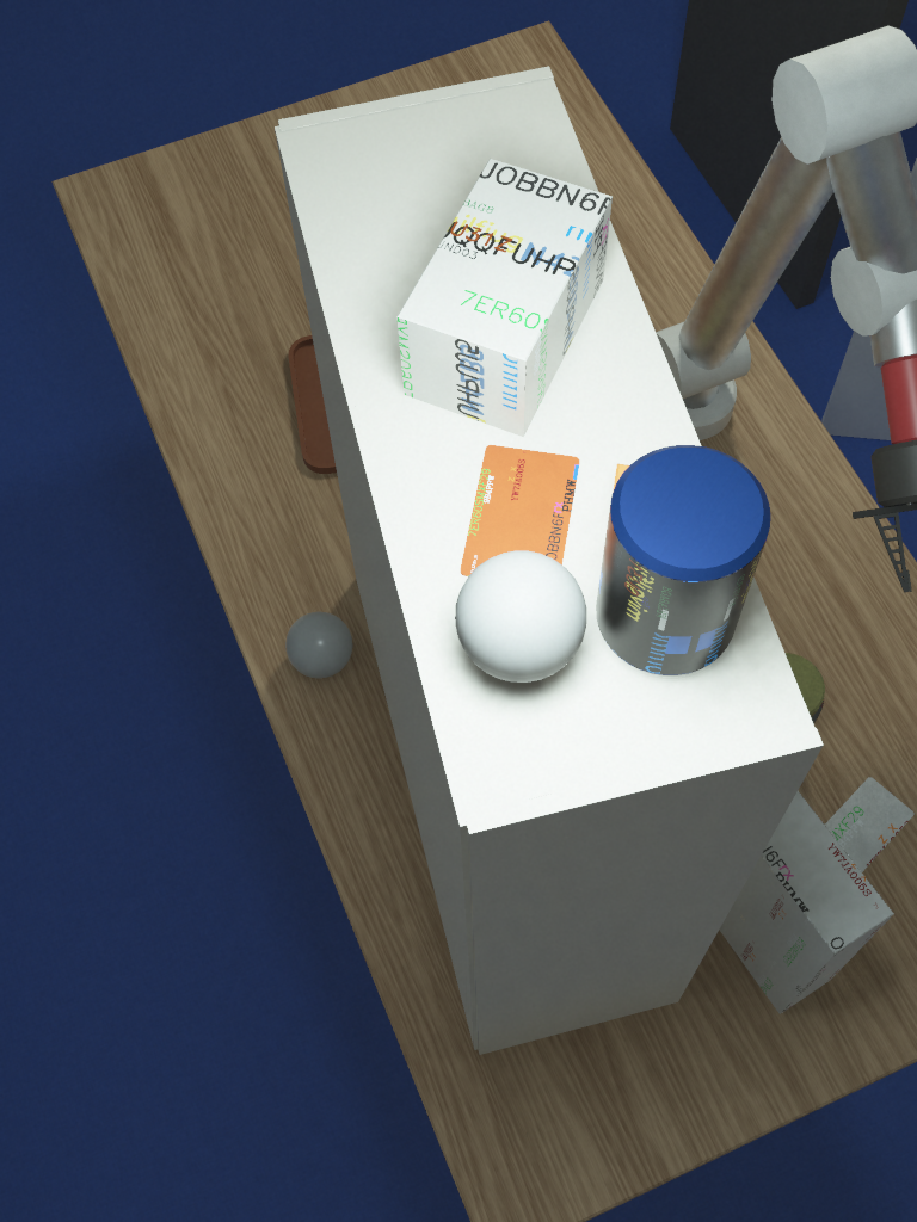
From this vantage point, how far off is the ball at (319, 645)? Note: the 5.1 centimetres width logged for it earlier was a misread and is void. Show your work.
Physical span ≈ 6.4 cm
Edge pixels: (285, 645), (351, 645)
Apparent span = 351 - 285 = 66 px
Focal length ≈ 1390 px
Depth = focal length × physical span / apparent span = 1390 × 6.4 / 66 = 134.8 cm
